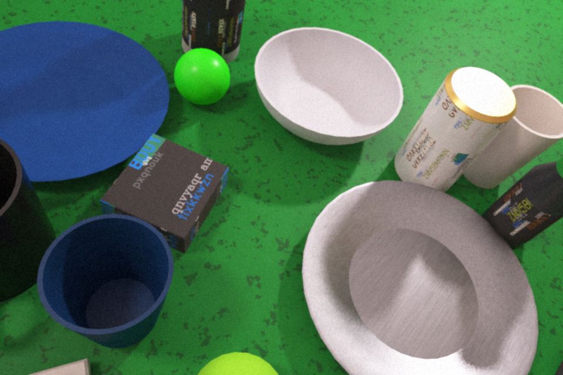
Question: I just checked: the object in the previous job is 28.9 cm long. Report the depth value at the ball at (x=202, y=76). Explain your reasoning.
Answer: Actual size ≈ 5.5 cm
Opposite edges: (174, 76), (229, 76)
Size in the image = 229 − 174 = 55 px
Focal length ≈ 450 px
Depth = focal length × actual size / size in the image = 450 × 5.5 / 55 = 45.0 cm
